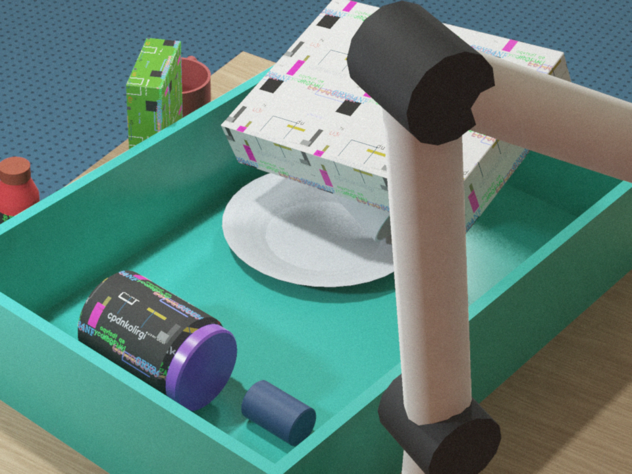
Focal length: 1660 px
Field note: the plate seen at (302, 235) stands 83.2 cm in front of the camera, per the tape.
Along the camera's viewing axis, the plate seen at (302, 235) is 83.2 cm out.
